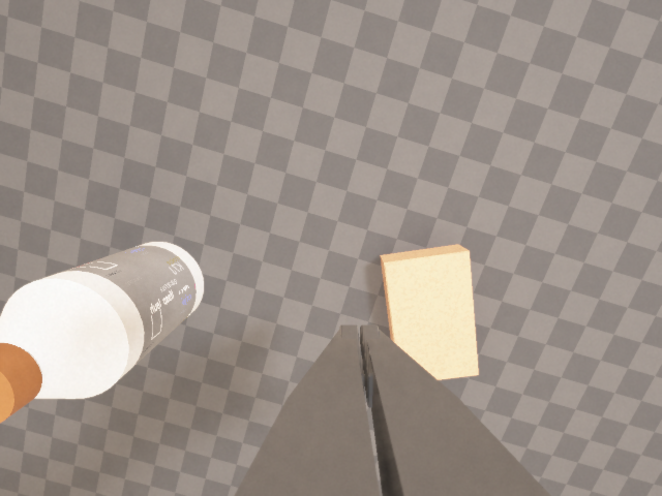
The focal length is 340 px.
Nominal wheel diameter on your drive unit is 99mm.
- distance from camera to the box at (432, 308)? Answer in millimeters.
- 248mm.
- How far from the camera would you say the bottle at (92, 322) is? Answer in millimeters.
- 166mm.
